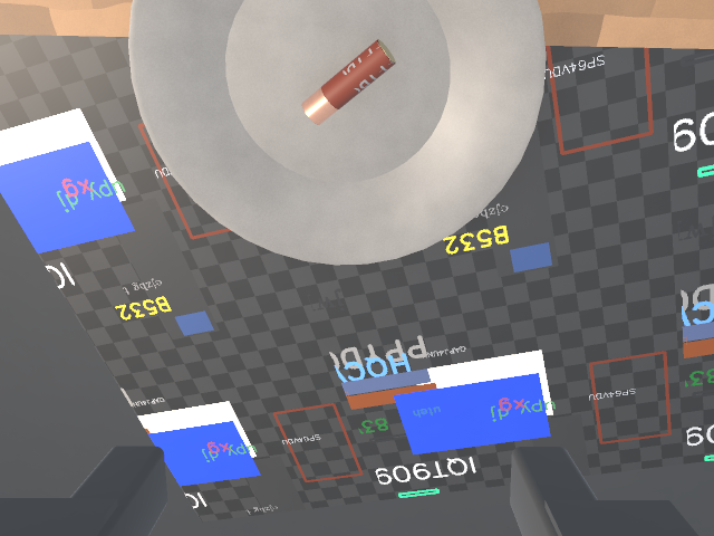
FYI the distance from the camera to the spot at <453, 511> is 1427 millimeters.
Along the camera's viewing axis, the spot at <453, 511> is 1427 millimeters out.
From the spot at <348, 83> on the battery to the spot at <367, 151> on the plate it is 43 millimeters.
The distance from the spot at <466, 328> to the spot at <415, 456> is 120 millimeters.
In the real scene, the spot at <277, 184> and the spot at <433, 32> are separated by 115 millimeters, point to point.
